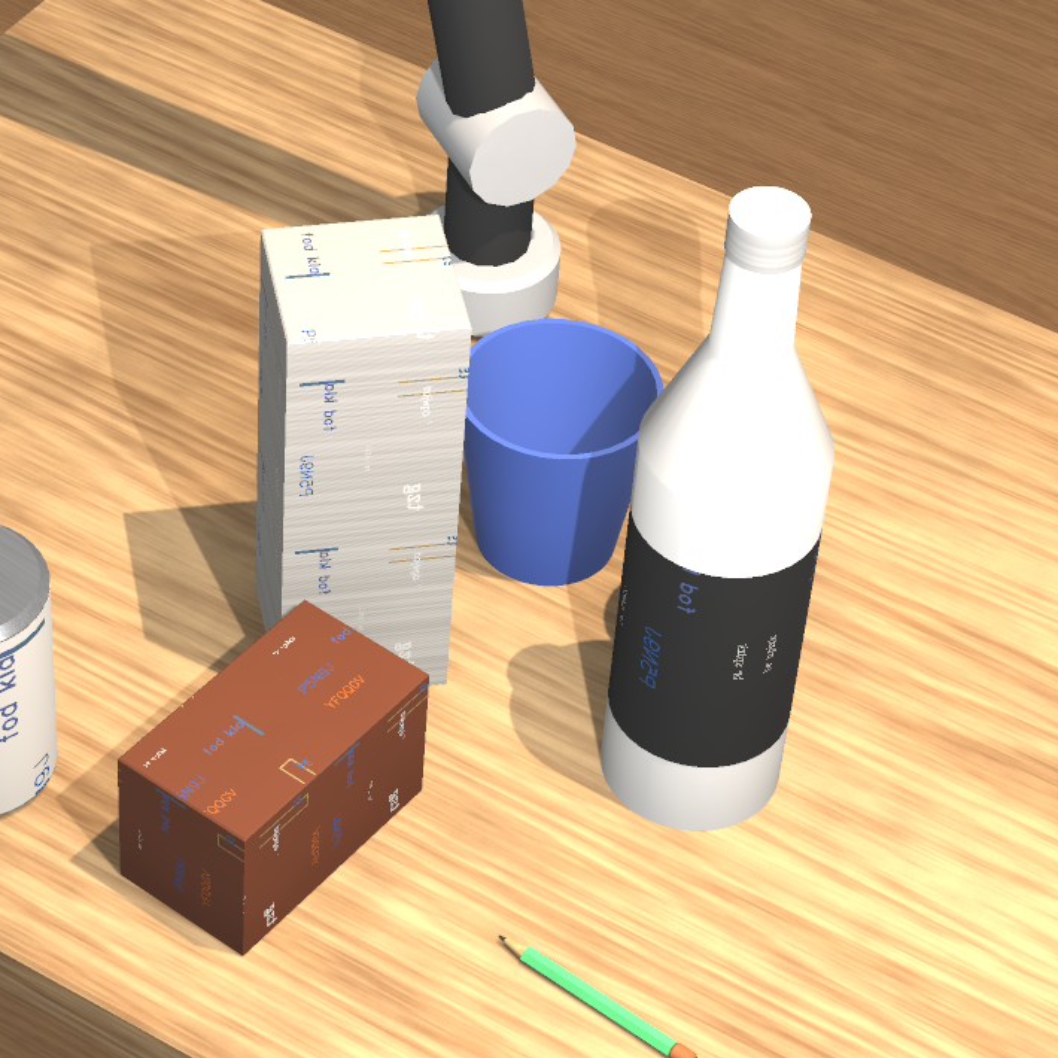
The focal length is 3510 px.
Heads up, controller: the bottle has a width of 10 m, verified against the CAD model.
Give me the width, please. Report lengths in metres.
About 0.07 m, going by the photo. Is 10 m a typo?
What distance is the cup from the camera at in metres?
Around 1.58 m.
